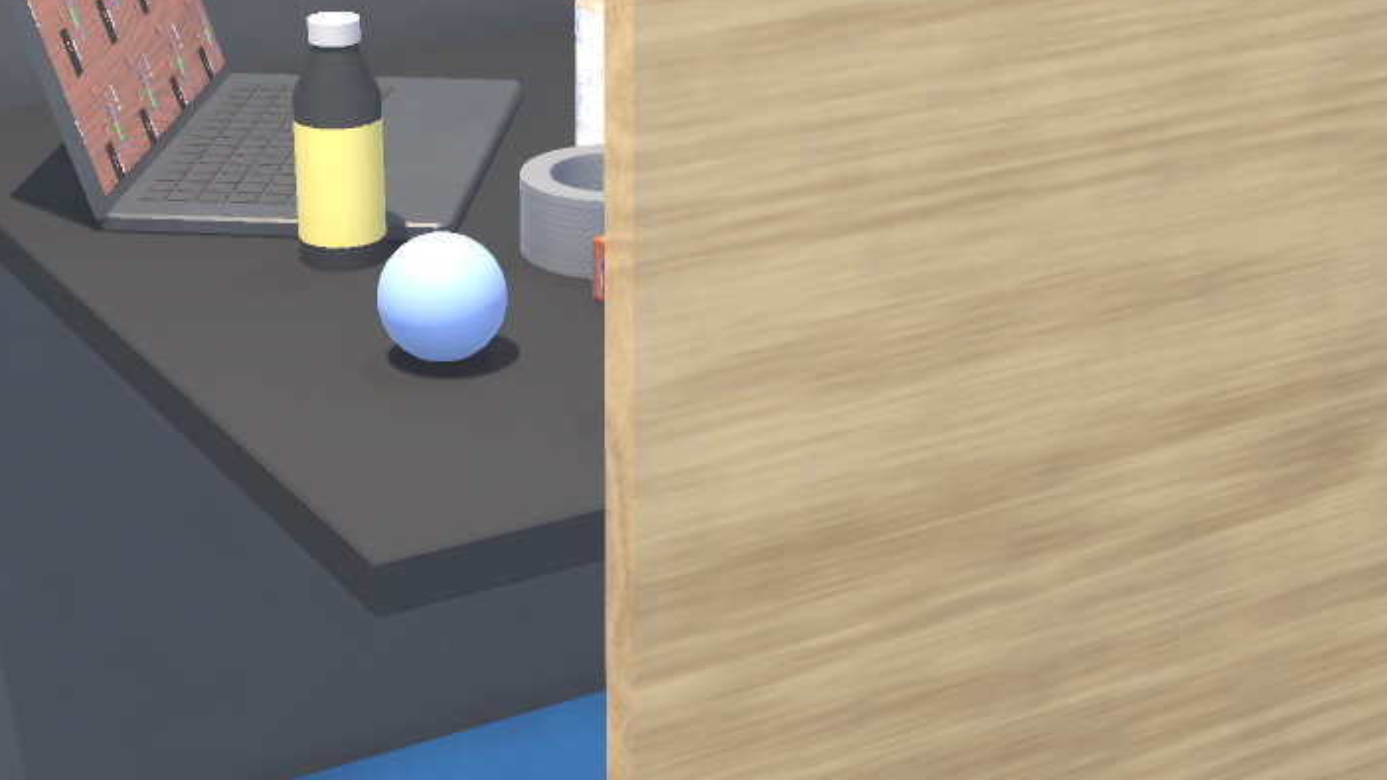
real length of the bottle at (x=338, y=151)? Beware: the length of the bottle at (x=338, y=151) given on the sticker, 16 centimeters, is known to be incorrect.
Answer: 15 centimeters
